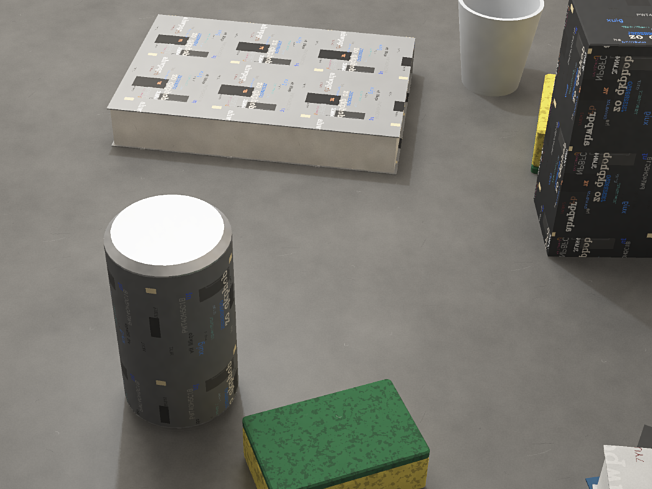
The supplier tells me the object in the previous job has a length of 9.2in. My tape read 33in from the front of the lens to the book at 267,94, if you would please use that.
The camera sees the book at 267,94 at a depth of 33in.
